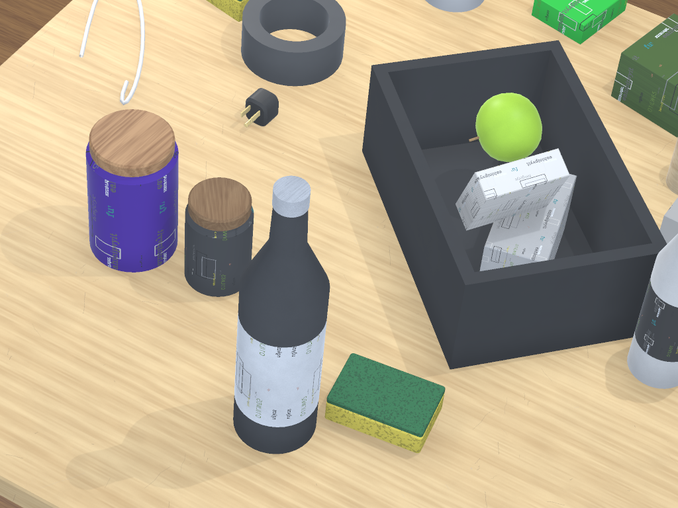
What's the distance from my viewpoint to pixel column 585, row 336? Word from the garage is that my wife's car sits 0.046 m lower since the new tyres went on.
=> 1.76 m.
